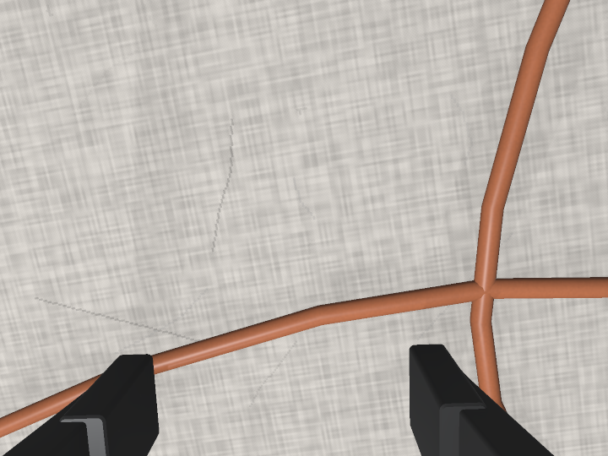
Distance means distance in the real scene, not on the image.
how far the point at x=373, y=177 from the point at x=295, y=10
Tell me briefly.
About 4.7 centimeters apart.
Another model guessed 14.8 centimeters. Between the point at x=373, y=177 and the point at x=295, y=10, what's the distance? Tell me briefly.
Close to 4.7 centimeters.
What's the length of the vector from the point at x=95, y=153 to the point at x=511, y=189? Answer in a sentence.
The distance is about 11.1 centimeters.
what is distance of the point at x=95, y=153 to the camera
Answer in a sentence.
It's 13.7 centimeters away.
